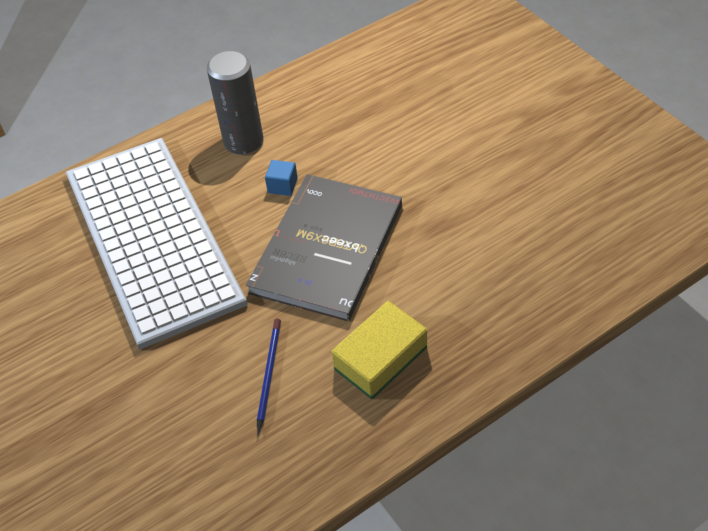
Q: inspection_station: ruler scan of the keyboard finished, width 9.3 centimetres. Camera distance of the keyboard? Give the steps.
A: True size ≈ 9.3 cm, as given
Edge pixels: (103, 260), (204, 218)
Size in the image = √((204 - 103)² + (260 - 218)²) = 109 px
Focal length ≈ 960 px
Distance from the camera = focal length × true size / size in the image = 960 × 9.3 / 109 = 81.9 cm
